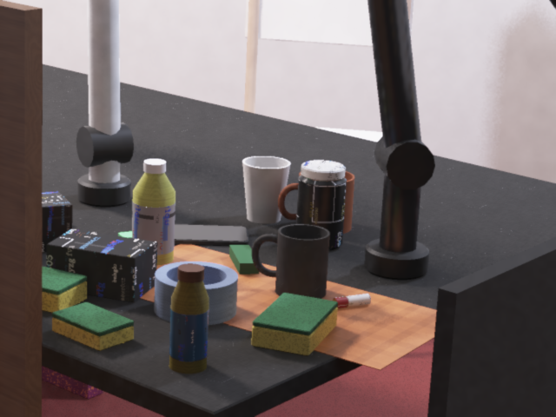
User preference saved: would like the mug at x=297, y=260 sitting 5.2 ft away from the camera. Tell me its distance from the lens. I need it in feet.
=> About 6.2 ft from the camera.
